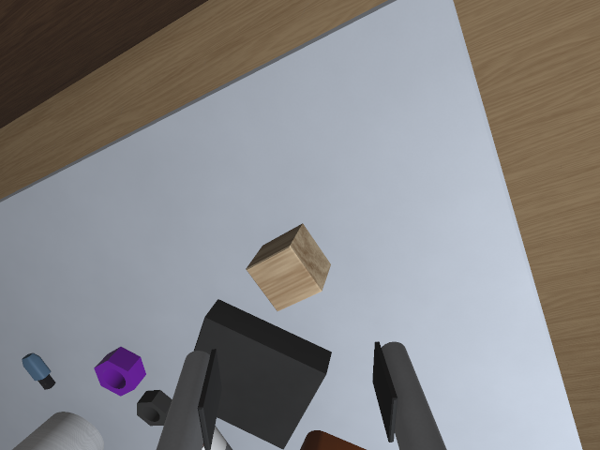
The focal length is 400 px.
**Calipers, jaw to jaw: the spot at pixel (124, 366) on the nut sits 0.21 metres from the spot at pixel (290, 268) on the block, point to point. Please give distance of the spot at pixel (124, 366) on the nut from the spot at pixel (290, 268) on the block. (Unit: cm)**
21 centimetres

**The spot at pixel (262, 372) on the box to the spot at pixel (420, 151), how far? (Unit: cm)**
Approx. 20 centimetres

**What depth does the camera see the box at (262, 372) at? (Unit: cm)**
Approx. 31.1 centimetres

